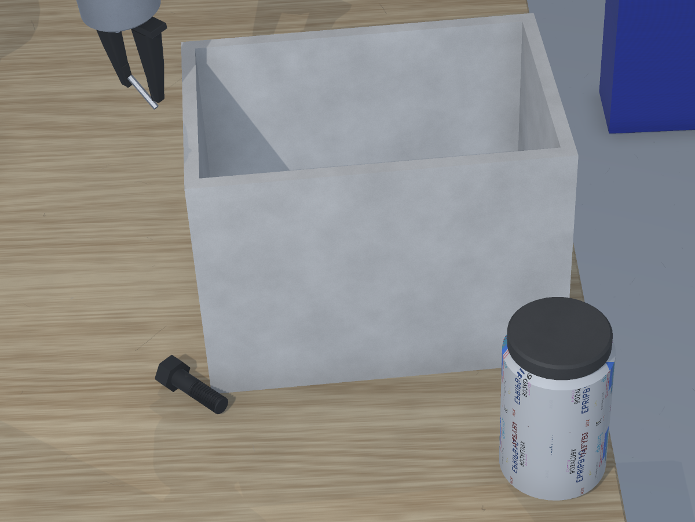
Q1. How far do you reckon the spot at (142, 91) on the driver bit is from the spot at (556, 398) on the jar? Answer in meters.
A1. Roughly 0.41 meters

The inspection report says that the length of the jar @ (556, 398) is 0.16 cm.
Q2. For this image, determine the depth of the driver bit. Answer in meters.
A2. Roughly 1.35 meters

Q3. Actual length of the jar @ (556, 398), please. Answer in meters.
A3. 0.16 cm can't be right. It looks like about 0.16 meters.

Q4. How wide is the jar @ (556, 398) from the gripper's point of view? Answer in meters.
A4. Roughly 0.08 meters

